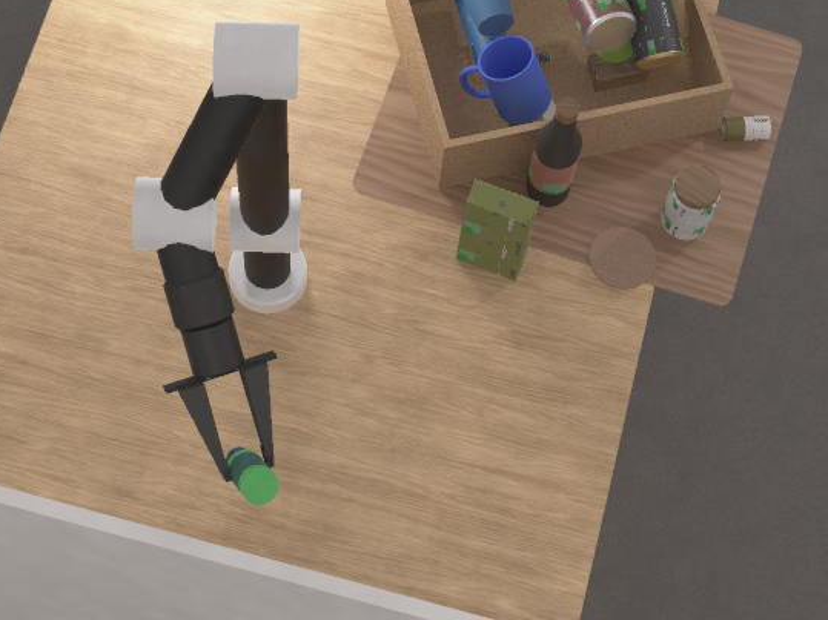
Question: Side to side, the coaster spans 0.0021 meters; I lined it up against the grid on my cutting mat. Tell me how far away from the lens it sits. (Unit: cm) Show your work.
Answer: 0.0021 meters can't be right, so I'll go by the picture.
Physical size ≈ 8.6 cm
Edges: (594, 244), (651, 273)
Size in pixels = sqrt((651 - 594)^2 + (273 - 244)^2) = 64 px
Focal length ≈ 1970 px
Depth = focal length * physical size / size in pixels = 1970 * 8.6 / 64 = 264.7 cm
